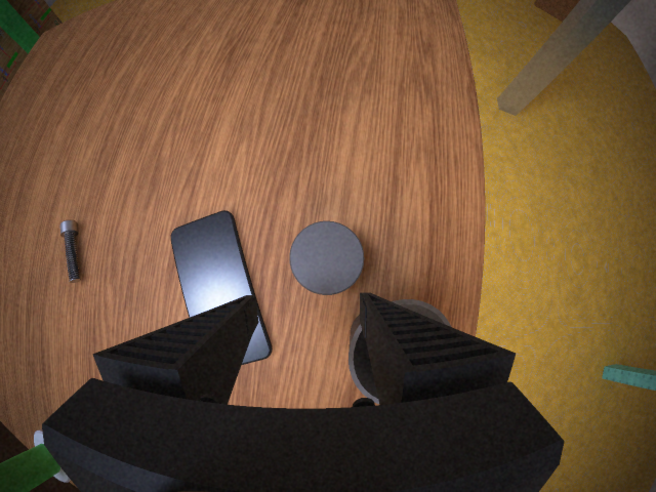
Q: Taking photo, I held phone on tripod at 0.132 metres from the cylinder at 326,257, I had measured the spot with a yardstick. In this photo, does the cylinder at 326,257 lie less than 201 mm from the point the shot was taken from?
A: Yep
